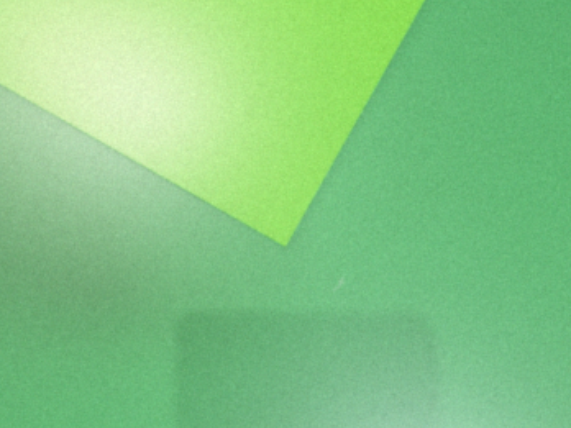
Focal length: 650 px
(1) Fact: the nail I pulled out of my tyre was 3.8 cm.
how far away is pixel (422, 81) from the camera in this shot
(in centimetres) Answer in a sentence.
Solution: The camera is separated from pixel (422, 81) by 16.6cm.
